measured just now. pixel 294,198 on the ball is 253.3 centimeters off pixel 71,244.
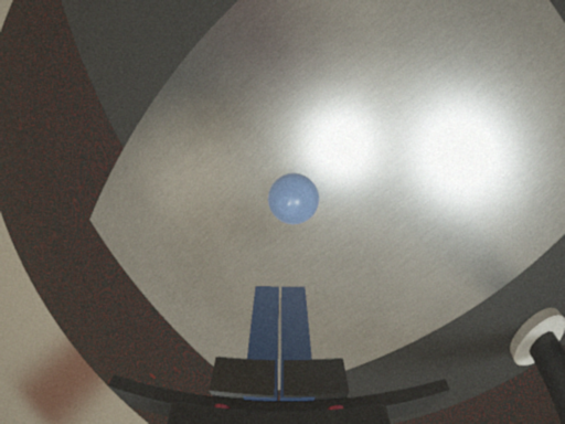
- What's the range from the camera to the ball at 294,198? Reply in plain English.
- Along the camera's viewing axis, the ball at 294,198 is 21.2 centimeters out.
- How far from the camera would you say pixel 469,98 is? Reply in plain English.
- The depth at pixel 469,98 is 18.2 centimeters.
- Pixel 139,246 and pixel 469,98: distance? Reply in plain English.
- Going straight from pixel 139,246 to pixel 469,98 covers 46.2 centimeters.
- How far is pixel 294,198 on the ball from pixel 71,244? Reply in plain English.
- The Euclidean distance from pixel 294,198 on the ball to pixel 71,244 measures 253.3 centimeters.
